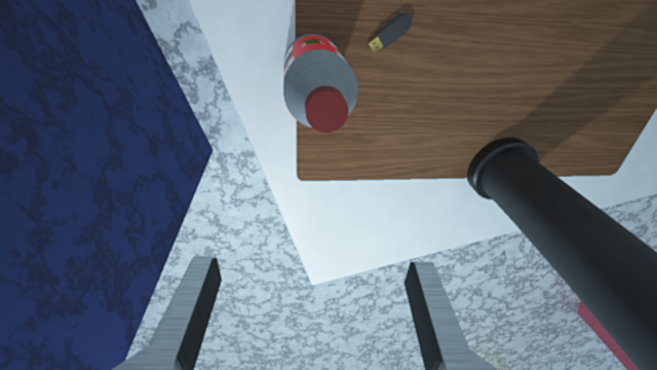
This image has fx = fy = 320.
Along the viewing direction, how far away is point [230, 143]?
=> 115.9 centimeters.
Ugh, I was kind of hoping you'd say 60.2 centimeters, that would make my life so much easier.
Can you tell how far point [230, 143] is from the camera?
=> 115.9 centimeters.
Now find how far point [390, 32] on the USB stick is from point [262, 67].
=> 13.9 centimeters.
